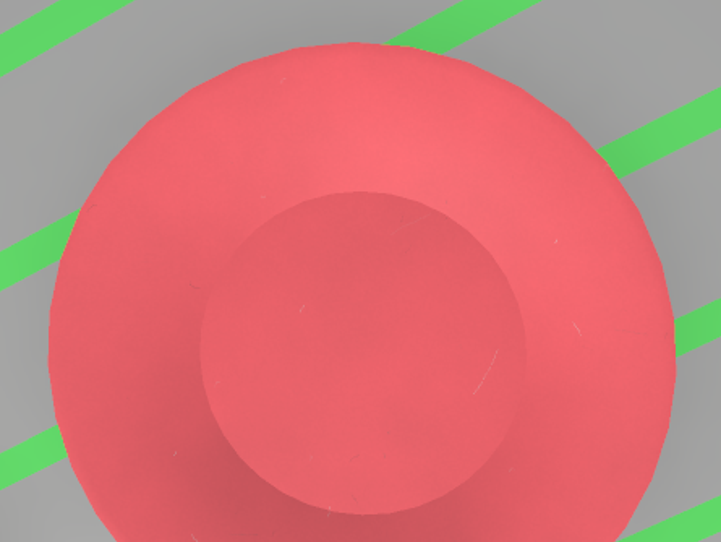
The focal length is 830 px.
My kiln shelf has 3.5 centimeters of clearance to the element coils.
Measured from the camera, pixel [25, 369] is 22.4 centimeters away.
